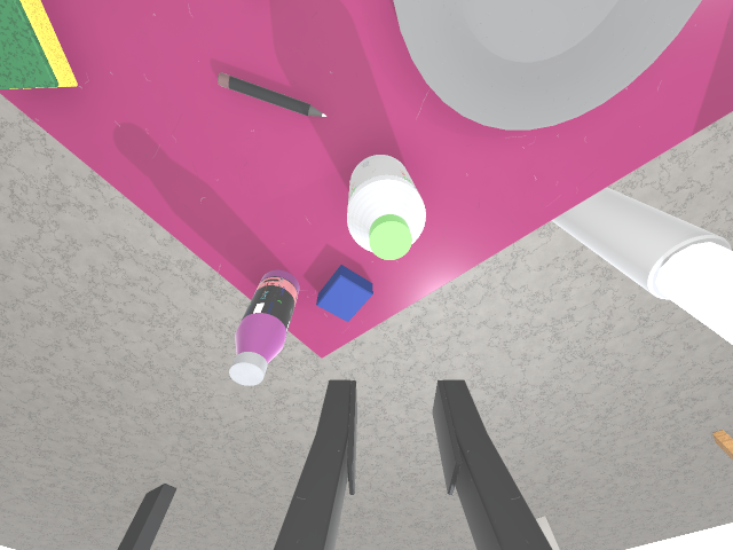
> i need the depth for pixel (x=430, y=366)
Roughly 166 cm from the viewpoint.
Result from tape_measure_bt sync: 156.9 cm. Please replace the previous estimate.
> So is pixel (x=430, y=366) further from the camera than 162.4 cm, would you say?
nope
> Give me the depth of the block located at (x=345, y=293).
It's 35.6 cm away.
